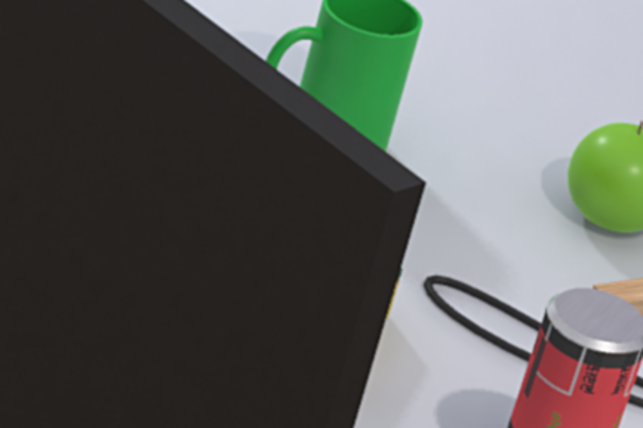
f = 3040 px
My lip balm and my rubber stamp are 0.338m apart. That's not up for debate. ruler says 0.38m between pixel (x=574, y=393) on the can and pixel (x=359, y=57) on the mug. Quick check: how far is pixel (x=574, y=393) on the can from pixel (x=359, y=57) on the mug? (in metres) 0.38m.
